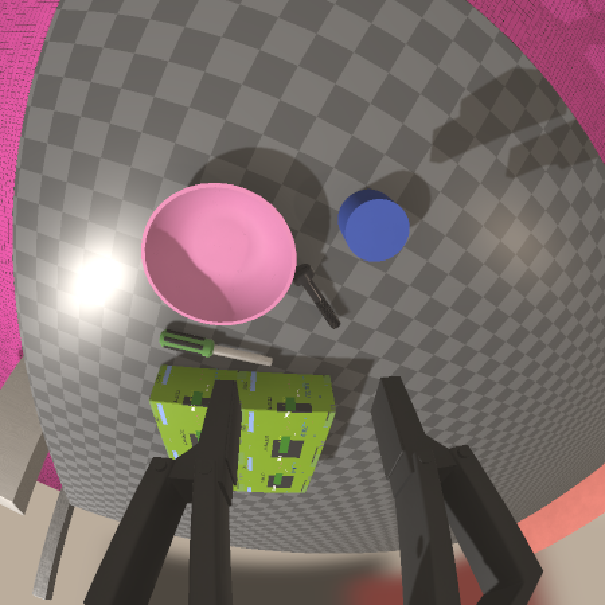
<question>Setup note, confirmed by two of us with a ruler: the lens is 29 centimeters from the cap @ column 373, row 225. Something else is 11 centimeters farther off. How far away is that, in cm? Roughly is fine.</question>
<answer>40 centimeters</answer>
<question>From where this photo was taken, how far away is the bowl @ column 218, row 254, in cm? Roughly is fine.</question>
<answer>33 centimeters</answer>
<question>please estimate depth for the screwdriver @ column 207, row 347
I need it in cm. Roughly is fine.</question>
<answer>38 centimeters</answer>
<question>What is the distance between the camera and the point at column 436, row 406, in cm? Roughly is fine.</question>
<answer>52 centimeters</answer>
